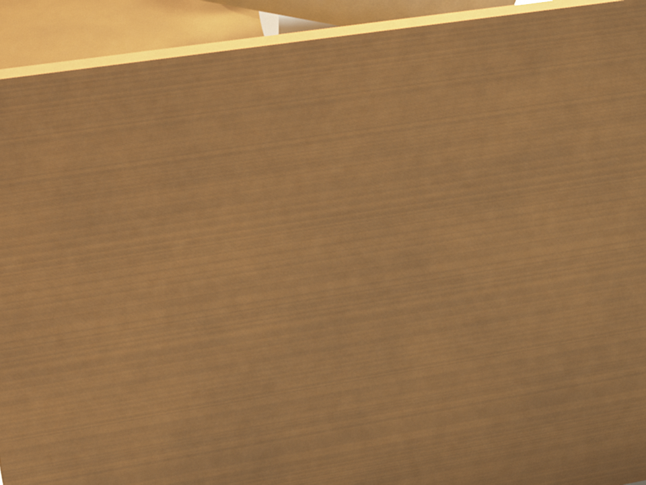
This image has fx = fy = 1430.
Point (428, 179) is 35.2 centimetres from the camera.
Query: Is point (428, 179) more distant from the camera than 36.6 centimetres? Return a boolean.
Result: false
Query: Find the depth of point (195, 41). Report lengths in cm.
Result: ~68.7 centimetres
